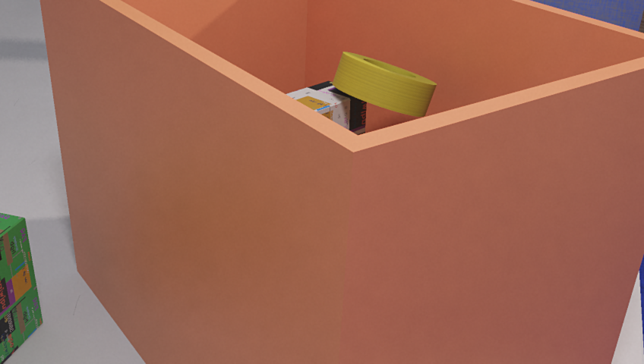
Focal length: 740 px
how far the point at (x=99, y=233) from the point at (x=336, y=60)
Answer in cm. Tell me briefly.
Straight line: 20.7 cm.
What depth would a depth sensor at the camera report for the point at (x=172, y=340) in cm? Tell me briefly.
39.9 cm from the camera.
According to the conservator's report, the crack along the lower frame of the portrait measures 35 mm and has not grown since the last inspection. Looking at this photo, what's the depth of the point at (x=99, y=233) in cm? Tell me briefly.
About 46.1 cm.
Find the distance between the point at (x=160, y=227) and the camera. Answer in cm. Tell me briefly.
Approximately 37.1 cm.
